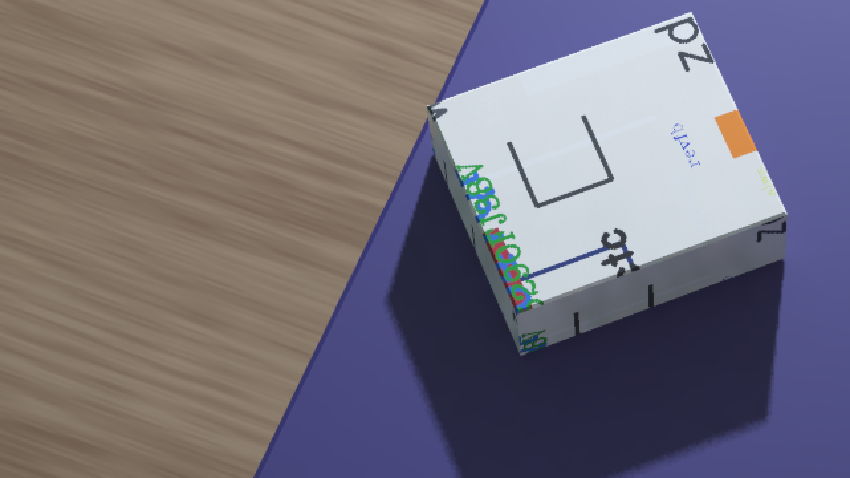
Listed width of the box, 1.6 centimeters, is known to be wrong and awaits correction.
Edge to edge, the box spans 8.4 centimeters.
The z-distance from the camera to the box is 103.8 centimeters.
